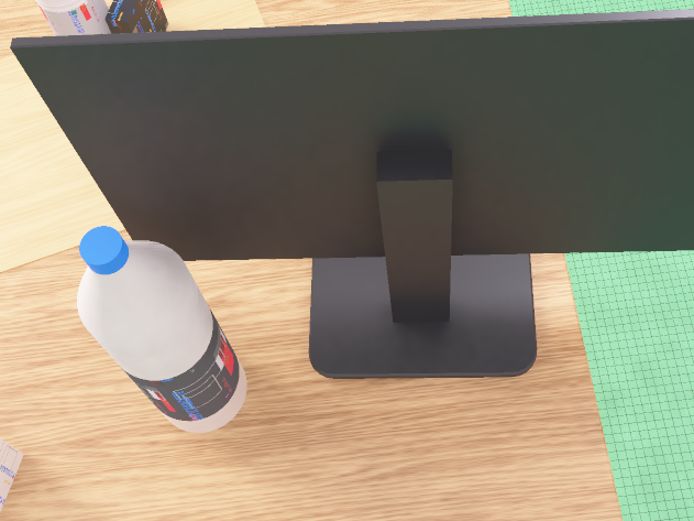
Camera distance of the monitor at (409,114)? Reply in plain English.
I'd say 65.6 centimeters.
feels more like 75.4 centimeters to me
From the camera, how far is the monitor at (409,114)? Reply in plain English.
About 65.6 centimeters.
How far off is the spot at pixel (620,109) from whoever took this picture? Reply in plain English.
Around 64.6 centimeters.
